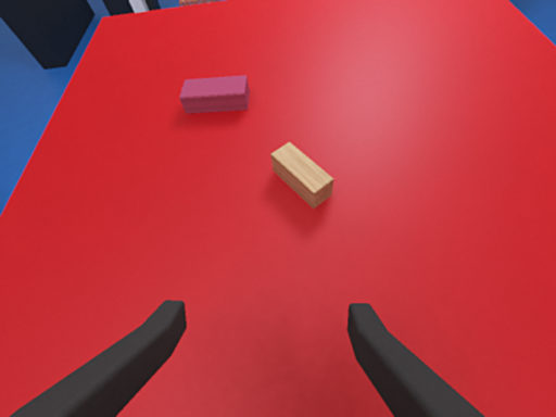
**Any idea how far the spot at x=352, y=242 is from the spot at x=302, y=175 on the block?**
about 0.071 m

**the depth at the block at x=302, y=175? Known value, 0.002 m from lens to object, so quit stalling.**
I think there's been a mix-up: it looks like 0.252 m, not 0.002 m.

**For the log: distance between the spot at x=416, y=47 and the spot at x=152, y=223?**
about 0.387 m

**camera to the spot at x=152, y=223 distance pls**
about 0.271 m

